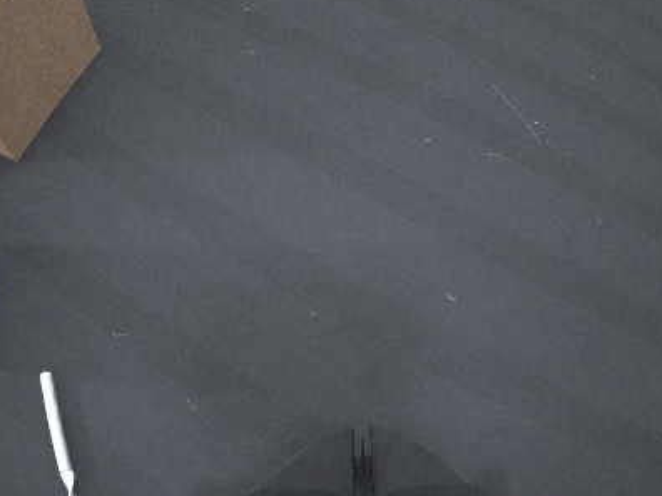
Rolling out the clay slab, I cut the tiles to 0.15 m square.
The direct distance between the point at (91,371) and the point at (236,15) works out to 0.154 m.
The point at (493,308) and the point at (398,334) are 0.032 m apart.
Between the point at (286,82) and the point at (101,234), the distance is 0.089 m.
